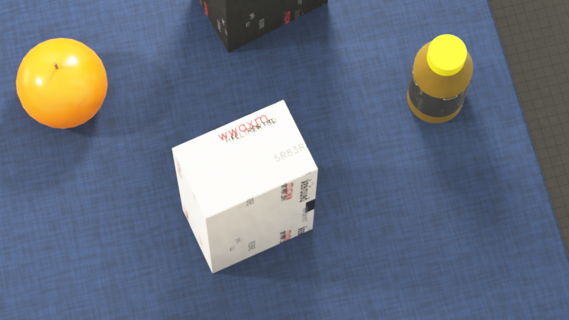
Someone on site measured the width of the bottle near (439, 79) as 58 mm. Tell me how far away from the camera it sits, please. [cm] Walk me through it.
Actual size = 5.8 cm (as stated)
Edges: (412, 71), (468, 86)
Size in pixels = √((468 - 412)² + (86 - 71)²) = 58 px
Focal length ≈ 1620 px
Depth = focal length × actual size / size in pixels = 1620 × 5.8 / 58 = 162.0 cm
